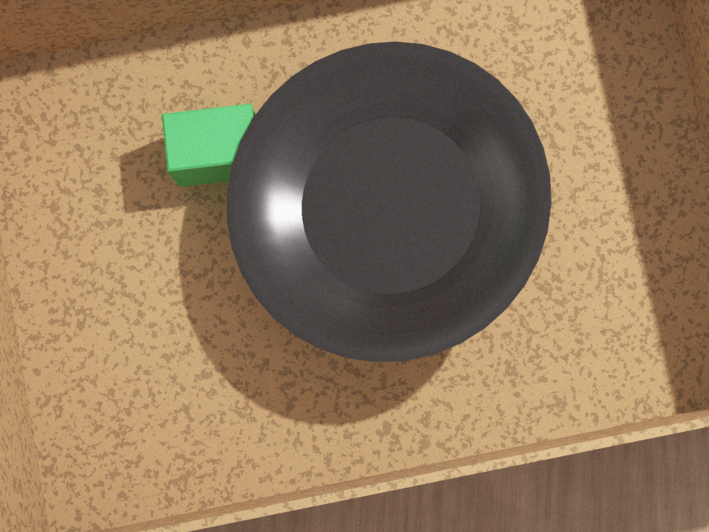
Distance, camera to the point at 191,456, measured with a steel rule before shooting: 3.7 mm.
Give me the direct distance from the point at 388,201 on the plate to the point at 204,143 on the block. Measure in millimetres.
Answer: 96 mm.
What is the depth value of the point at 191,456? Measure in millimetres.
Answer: About 677 mm, going by the photo. Is 3.7 mm a typo?
